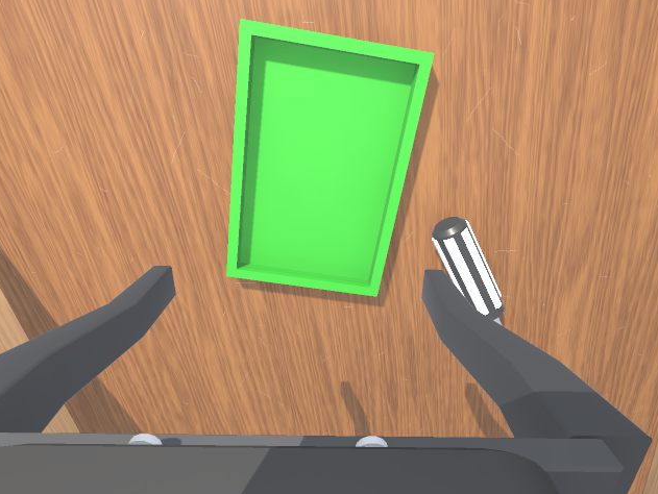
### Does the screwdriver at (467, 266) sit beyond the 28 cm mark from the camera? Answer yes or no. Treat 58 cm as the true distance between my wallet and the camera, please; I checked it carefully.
No

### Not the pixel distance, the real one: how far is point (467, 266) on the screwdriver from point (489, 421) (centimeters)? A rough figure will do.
17 cm

